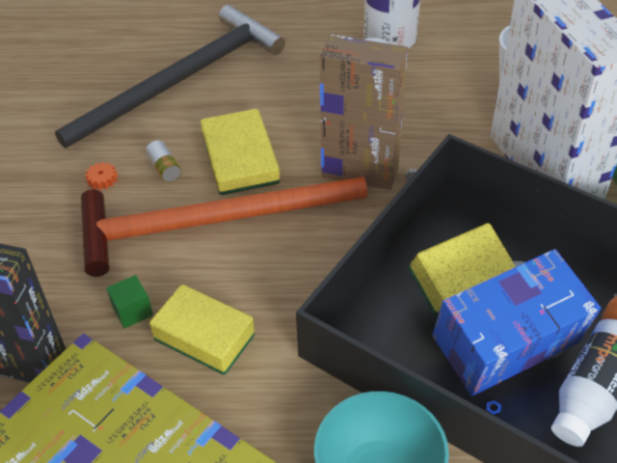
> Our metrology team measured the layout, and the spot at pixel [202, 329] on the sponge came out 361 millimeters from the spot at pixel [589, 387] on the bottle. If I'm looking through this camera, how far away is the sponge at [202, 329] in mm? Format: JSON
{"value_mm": 862}
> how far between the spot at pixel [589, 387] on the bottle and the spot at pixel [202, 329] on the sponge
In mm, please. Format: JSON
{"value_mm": 361}
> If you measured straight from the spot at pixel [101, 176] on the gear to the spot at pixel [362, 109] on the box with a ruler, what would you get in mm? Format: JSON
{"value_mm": 319}
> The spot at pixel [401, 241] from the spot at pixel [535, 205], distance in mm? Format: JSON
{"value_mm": 151}
